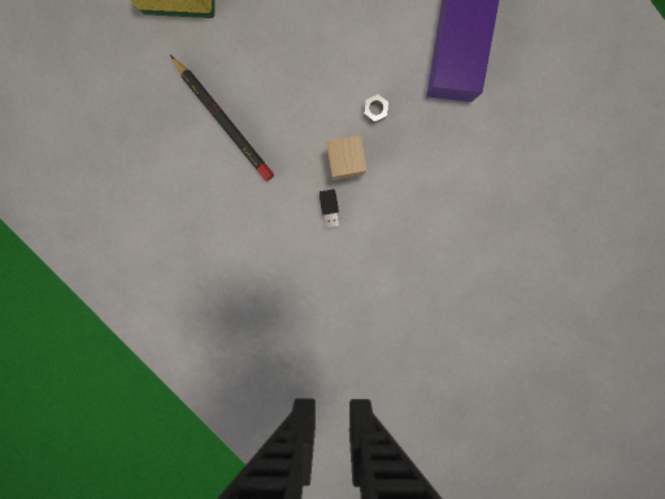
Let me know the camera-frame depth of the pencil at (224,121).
26.7 cm.

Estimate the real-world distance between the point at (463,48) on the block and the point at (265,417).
38 cm.

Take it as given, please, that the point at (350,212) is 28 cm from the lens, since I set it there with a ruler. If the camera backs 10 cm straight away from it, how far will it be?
38 cm.

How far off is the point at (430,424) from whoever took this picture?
30.3 cm.

